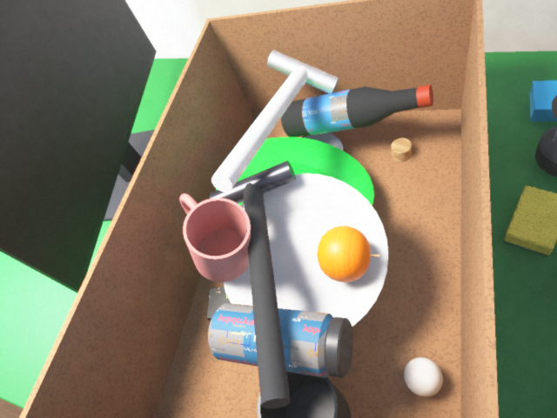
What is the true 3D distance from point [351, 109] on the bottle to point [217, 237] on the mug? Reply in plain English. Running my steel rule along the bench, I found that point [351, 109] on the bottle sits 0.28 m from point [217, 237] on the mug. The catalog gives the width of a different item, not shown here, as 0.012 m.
As the crow flies, point [351, 109] on the bottle to point [217, 237] on the mug is 0.28 m.

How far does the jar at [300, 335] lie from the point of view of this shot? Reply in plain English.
The camera is separated from the jar at [300, 335] by 0.402 m.

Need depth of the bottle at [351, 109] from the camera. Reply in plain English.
The range from the camera to the bottle at [351, 109] is 0.621 m.

